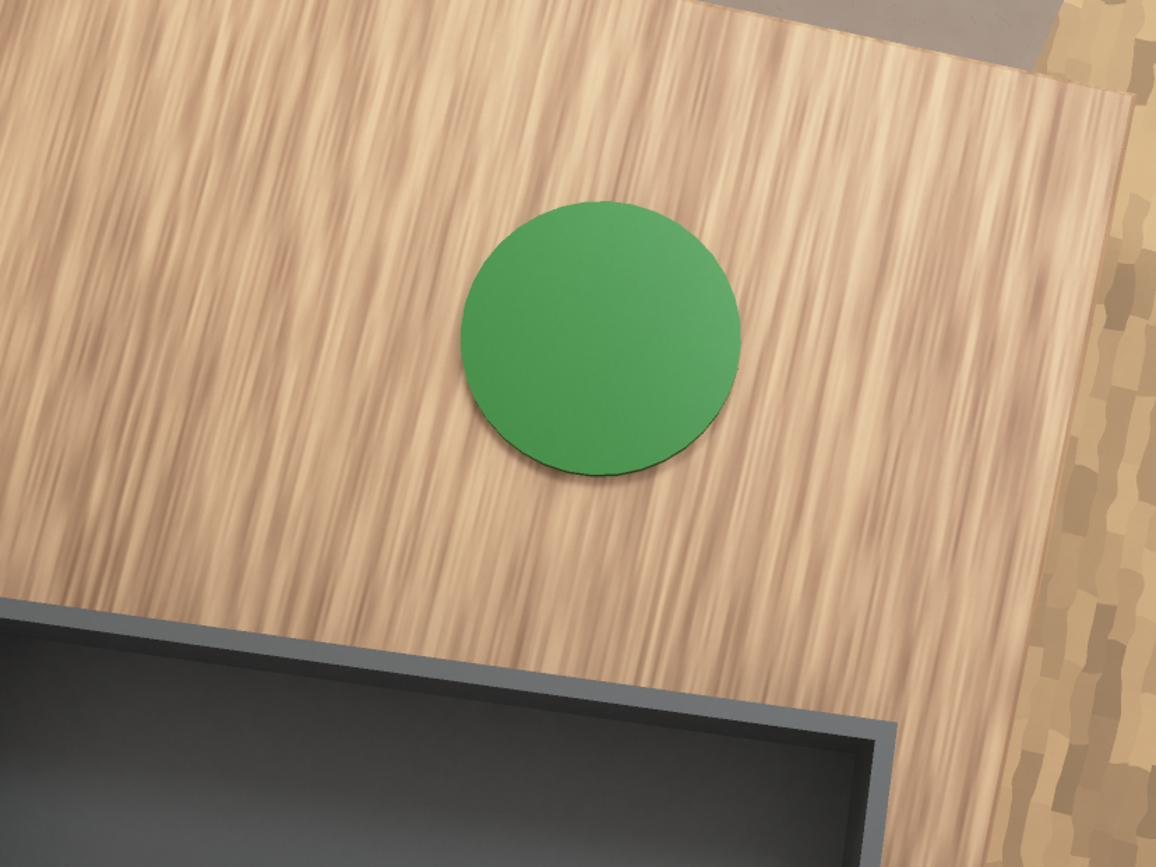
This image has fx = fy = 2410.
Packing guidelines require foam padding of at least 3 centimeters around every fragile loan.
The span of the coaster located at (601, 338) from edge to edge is 9.2 centimeters.
